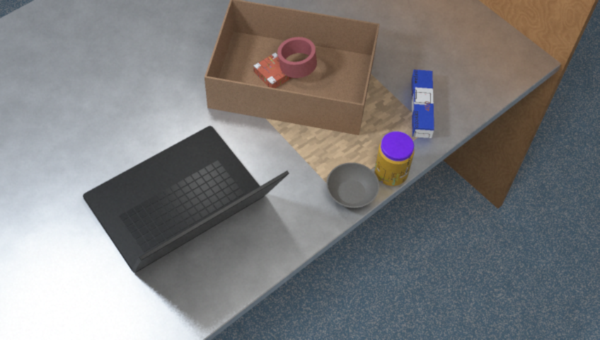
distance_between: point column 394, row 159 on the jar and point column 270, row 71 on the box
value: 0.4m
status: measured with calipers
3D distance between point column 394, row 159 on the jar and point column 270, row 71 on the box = 0.4m
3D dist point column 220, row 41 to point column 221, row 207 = 0.4m
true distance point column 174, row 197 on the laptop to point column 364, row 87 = 0.5m
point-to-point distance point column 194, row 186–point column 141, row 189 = 0.1m
